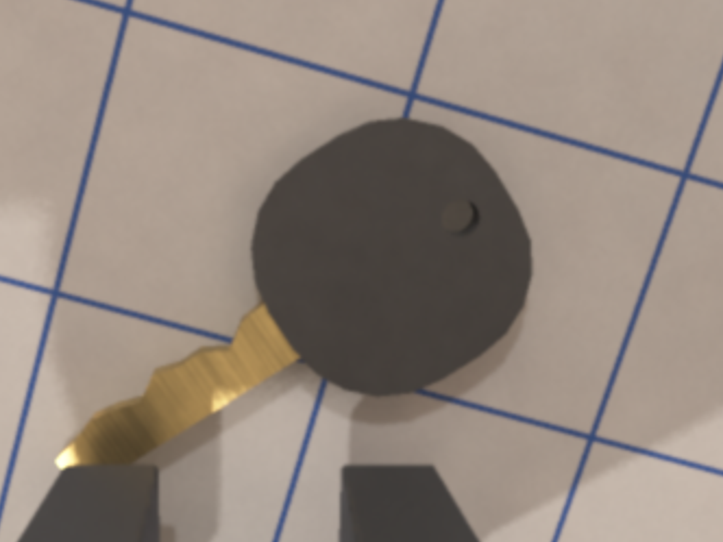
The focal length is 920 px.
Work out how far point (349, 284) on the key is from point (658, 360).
around 3.6 cm

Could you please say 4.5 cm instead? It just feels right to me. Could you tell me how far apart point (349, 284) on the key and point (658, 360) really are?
around 3.6 cm

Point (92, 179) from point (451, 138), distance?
around 3.8 cm

